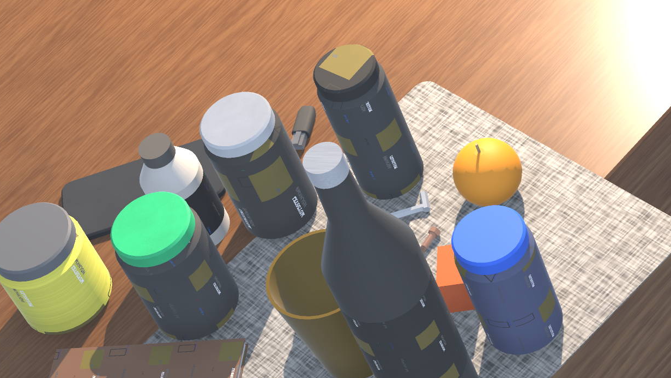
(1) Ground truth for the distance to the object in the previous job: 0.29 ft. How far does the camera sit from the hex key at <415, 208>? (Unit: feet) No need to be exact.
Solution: 6 ft, roughly.
